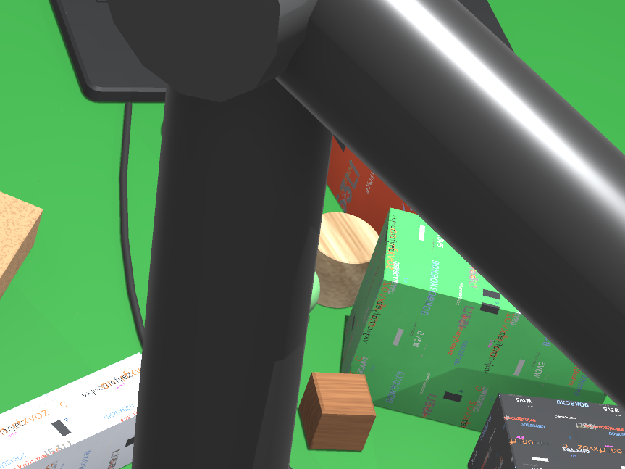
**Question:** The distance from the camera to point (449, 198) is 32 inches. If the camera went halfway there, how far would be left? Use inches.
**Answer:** 16

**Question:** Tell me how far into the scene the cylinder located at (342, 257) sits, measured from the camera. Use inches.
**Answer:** 56.4

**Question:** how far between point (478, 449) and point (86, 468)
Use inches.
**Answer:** 8

